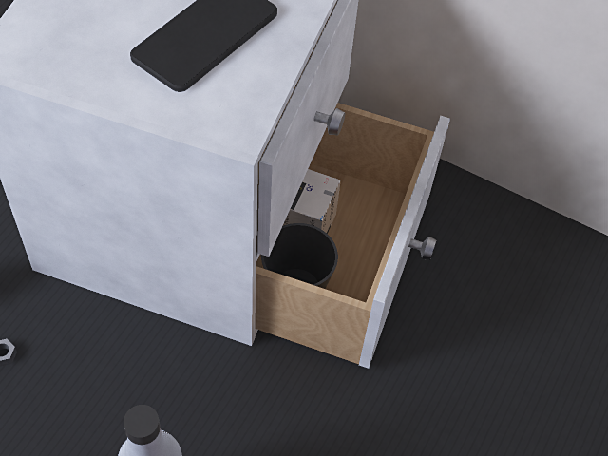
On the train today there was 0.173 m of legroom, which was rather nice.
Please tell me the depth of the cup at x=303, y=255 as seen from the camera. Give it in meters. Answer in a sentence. The camera is 1.154 m from the cup at x=303, y=255.
